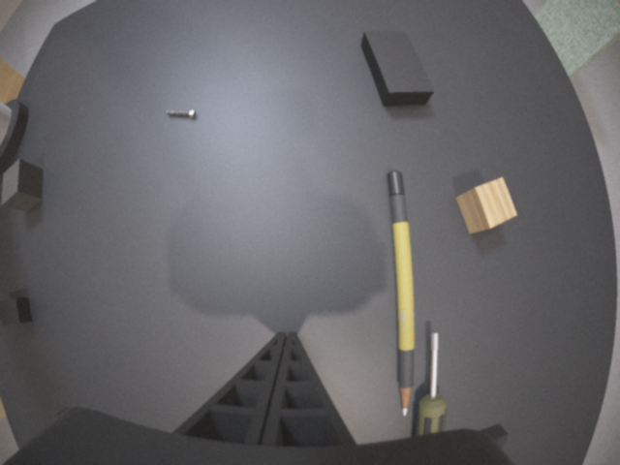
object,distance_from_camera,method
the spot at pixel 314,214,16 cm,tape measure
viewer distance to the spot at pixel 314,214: 16 cm
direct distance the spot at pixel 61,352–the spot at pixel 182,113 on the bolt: 21.2 cm
